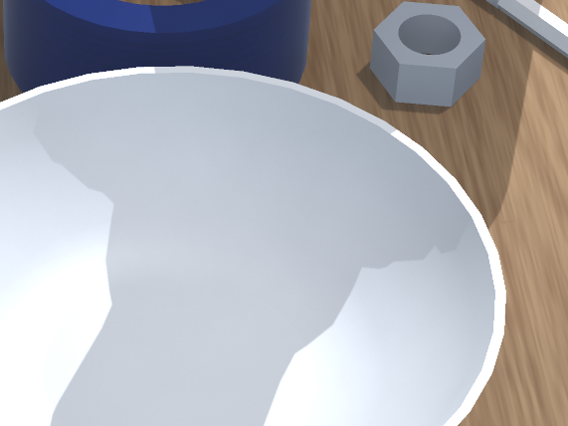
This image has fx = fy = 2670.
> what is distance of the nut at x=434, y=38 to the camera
35.5 in.
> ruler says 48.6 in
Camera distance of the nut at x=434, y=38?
48.6 in.
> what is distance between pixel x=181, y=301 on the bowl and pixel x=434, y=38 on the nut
8 in.
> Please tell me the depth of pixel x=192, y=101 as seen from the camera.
44.7 in.
